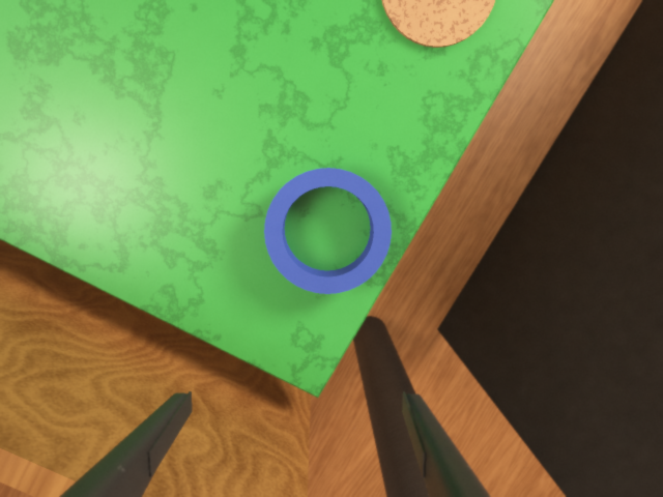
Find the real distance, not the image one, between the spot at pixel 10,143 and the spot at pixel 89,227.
Roughly 0.092 metres
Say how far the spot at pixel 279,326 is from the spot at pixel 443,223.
Roughly 0.745 metres
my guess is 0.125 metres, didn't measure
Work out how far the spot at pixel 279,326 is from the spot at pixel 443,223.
Roughly 0.745 metres
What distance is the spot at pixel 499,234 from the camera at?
Roughly 1.039 metres
